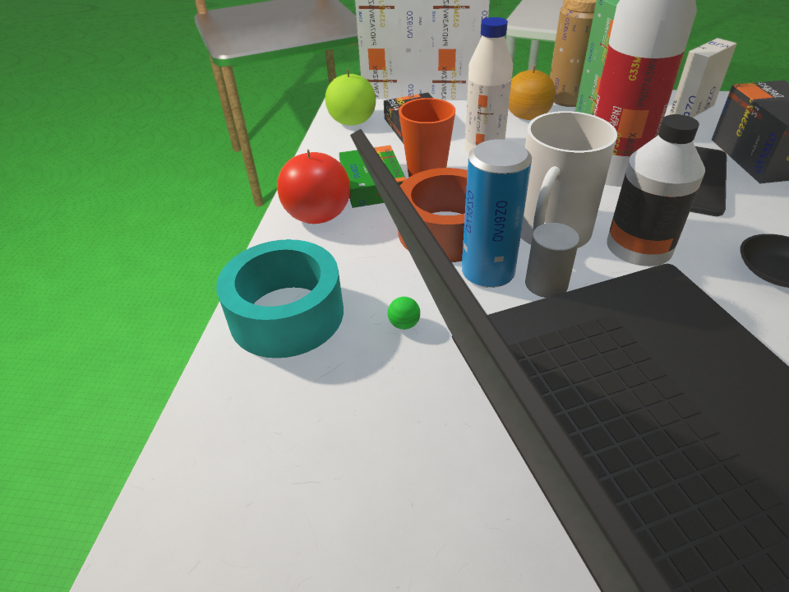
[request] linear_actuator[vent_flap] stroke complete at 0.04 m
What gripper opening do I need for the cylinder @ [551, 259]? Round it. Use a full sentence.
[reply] The width of the cylinder @ [551, 259] is 0.04 m.
